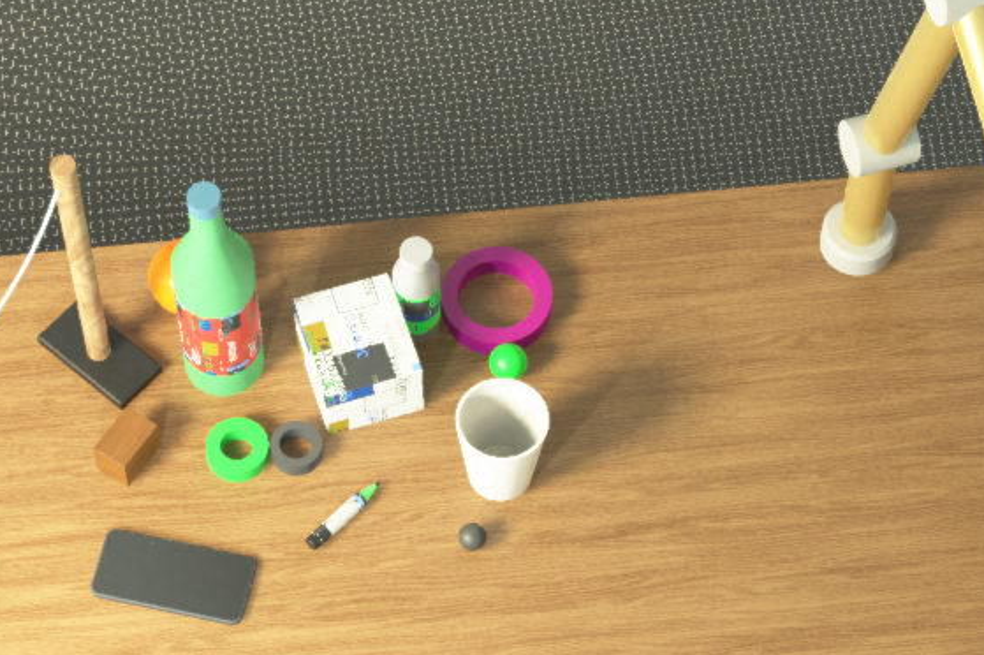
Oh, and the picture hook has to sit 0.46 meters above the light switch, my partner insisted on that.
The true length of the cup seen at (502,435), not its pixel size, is 0.11 meters.
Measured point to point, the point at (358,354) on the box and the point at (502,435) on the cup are 0.16 meters apart.
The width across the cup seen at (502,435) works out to 0.08 meters.
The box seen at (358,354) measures 0.1 meters across.
